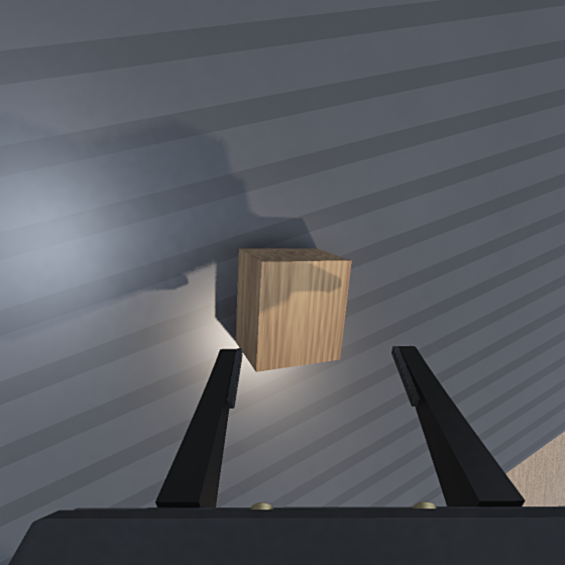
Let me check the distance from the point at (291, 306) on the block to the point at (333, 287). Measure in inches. 0.9 inches
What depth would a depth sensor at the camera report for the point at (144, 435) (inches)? 7.1 inches
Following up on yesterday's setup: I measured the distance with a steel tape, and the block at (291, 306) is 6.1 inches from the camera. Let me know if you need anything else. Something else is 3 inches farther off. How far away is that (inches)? 9.1 inches
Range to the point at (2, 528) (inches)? 6.4 inches
